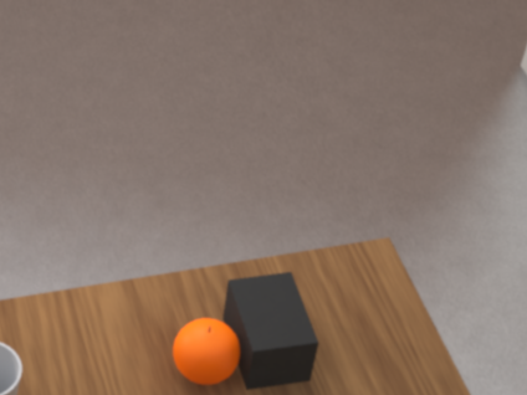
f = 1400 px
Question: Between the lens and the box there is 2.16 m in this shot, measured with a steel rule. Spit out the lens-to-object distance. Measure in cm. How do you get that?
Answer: Distance ~ 216.0 cm (given)
No estimate is needed, so the answer is 216.0 cm.
